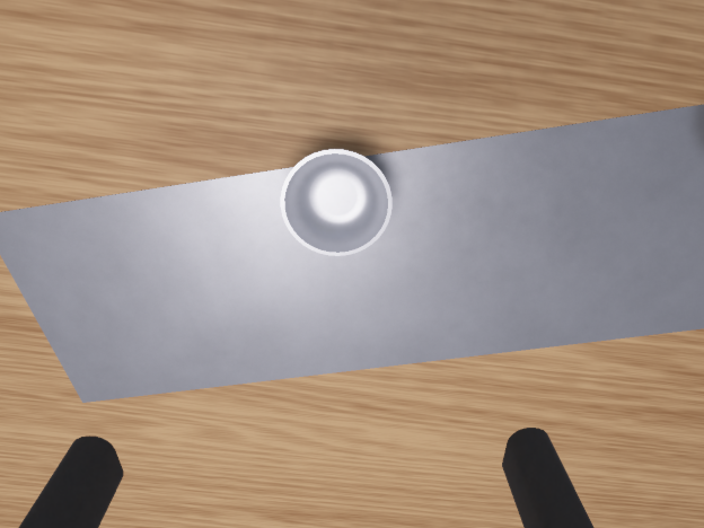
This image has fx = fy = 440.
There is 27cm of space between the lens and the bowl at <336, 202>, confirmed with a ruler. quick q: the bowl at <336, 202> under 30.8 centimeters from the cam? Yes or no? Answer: Yes.
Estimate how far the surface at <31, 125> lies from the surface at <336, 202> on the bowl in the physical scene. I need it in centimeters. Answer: Around 18 centimeters.
